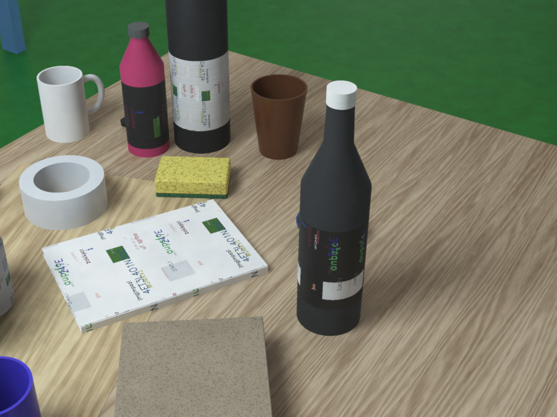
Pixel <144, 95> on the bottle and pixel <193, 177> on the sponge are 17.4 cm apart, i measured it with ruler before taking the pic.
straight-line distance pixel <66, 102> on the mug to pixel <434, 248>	70.3 cm
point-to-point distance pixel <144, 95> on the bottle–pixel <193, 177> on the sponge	17.4 cm
